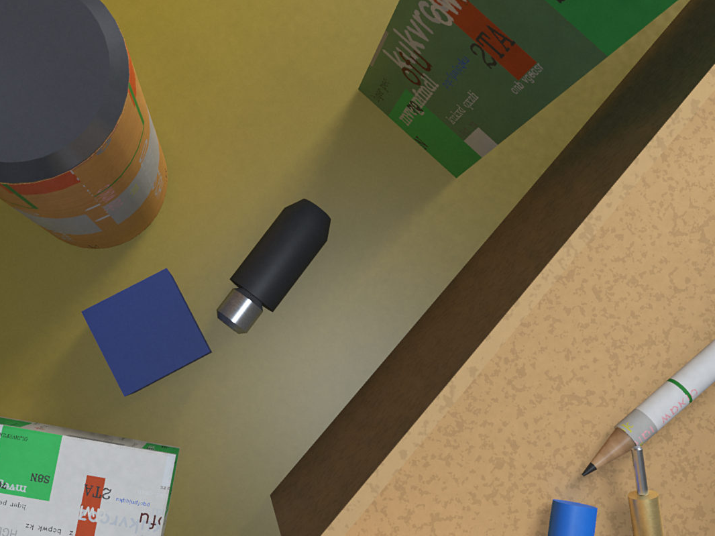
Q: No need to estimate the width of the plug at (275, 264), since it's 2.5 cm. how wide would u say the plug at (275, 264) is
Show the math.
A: Actual size: about 2.5 cm (your figure)
Answer: 2.5 cm
